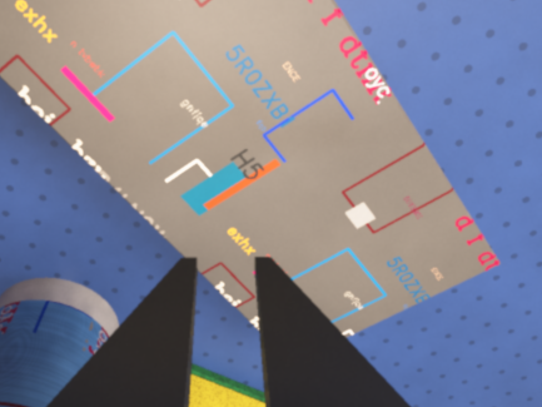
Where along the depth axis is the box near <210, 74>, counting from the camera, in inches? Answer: about 5.7 inches
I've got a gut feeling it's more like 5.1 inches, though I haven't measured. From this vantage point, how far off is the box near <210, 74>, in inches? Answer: about 5.7 inches
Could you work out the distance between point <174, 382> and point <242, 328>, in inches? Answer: about 7.4 inches
